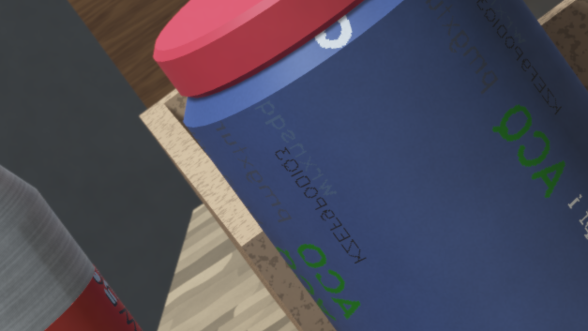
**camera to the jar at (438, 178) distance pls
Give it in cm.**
Approximately 108.7cm.

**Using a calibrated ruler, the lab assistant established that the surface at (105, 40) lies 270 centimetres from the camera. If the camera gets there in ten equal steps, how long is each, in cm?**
That would be 27cm.

